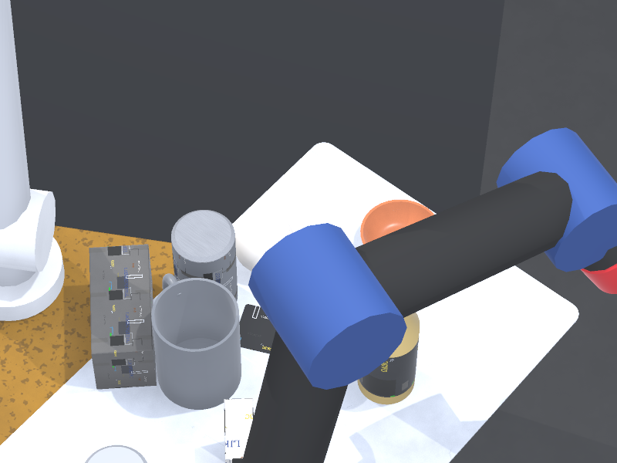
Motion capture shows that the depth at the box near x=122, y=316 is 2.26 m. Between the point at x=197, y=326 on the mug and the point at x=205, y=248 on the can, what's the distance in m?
0.11 m
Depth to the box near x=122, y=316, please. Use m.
2.26 m
